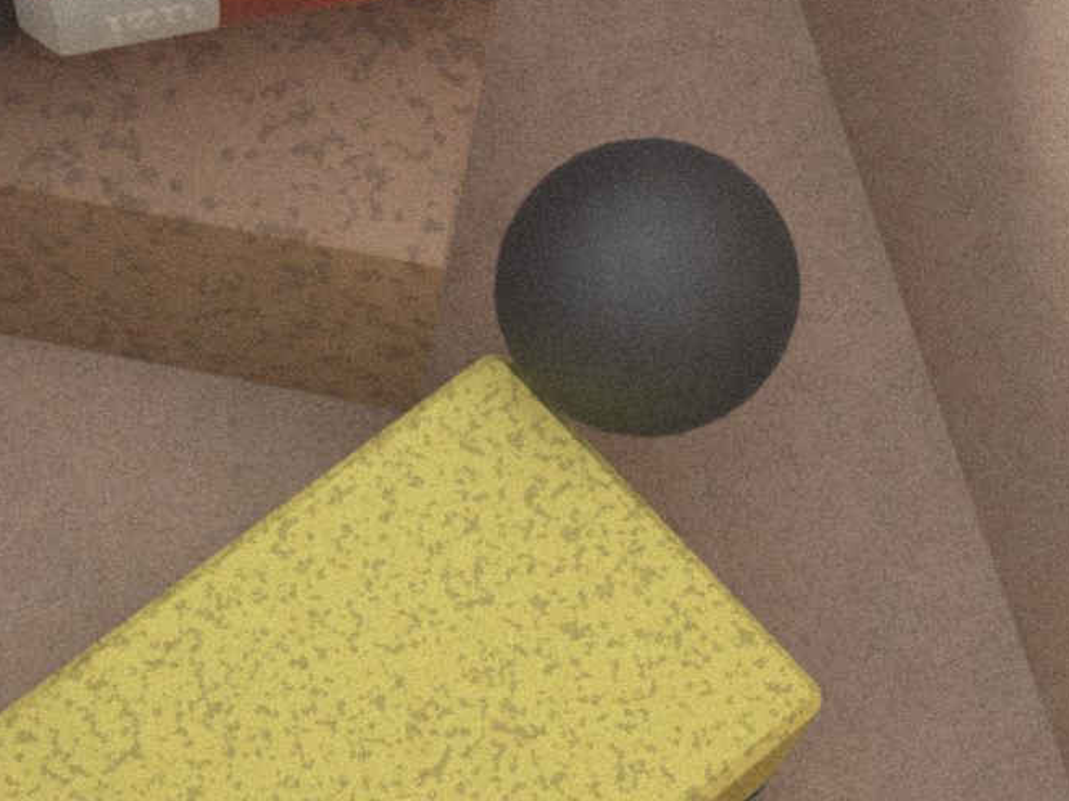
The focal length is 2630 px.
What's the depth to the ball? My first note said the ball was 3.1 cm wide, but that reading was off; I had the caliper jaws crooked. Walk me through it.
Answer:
True size ≈ 4.1 cm
Opposite edges: (521, 371), (772, 204)
Apparent size = sqrt((772 - 521)^2 + (371 - 204)^2) = 301 px
Depth = focal length * true size / apparent size = 2630 * 4.1 / 301 = 35.8 cm
